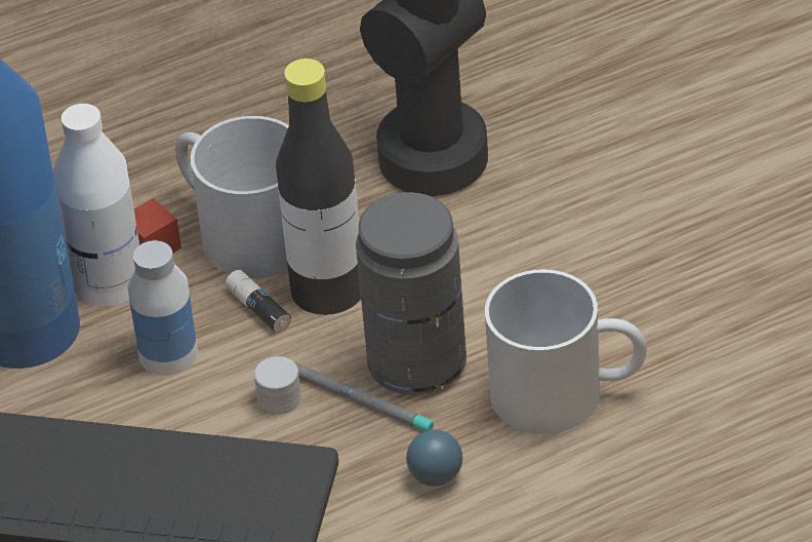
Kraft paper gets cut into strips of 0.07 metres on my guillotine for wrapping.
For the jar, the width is 0.08 metres.
